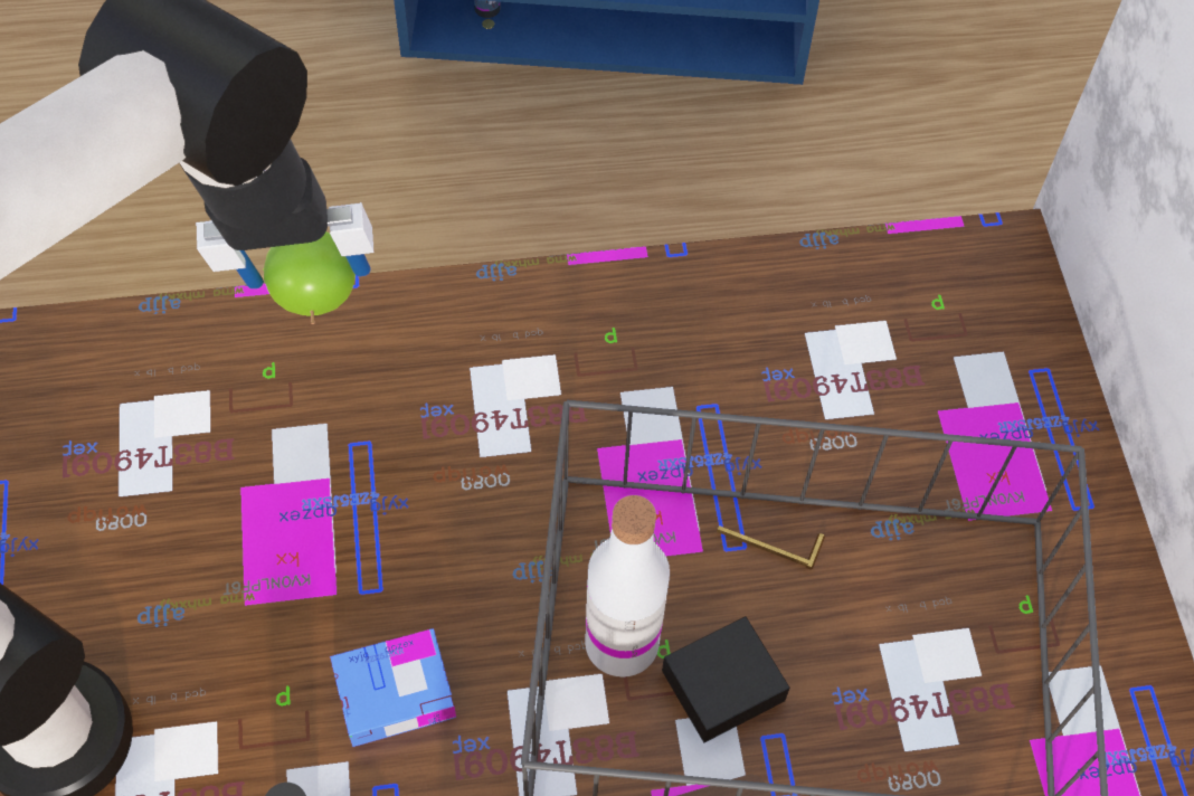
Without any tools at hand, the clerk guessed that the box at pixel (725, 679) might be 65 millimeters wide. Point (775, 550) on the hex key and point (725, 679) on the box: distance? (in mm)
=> 136 millimeters
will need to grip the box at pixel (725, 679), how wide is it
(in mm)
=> 81 millimeters
